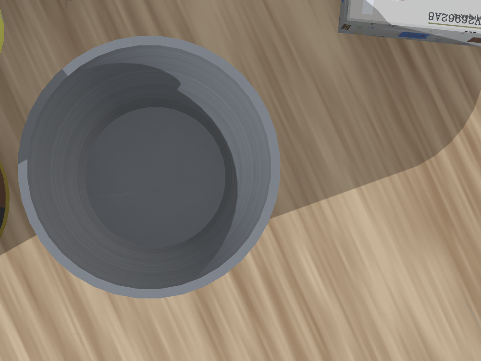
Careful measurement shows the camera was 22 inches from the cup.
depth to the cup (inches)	22
